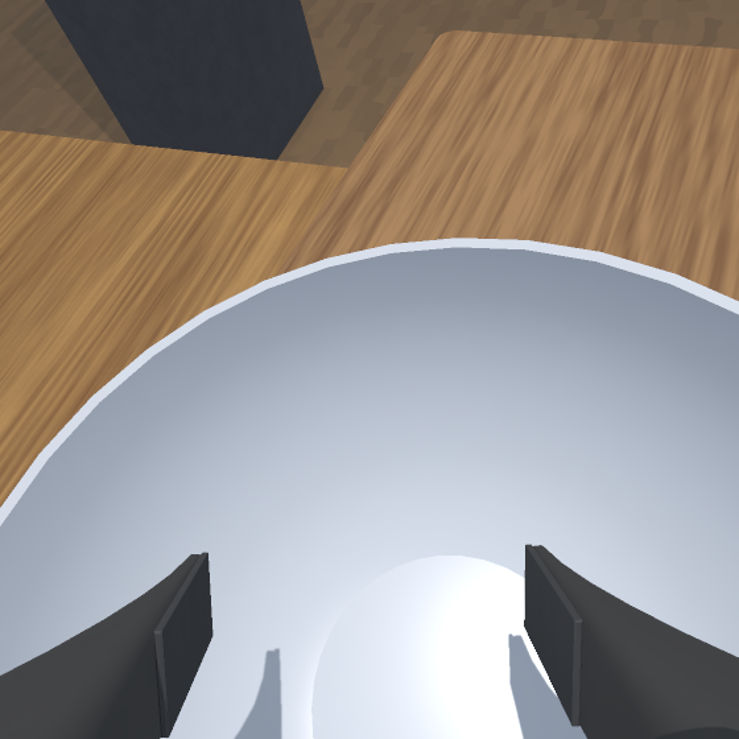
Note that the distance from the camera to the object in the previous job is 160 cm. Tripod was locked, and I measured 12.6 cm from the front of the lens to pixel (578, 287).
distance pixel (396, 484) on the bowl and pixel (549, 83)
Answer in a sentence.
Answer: I get 20 cm.
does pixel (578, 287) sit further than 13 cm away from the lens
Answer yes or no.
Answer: No.
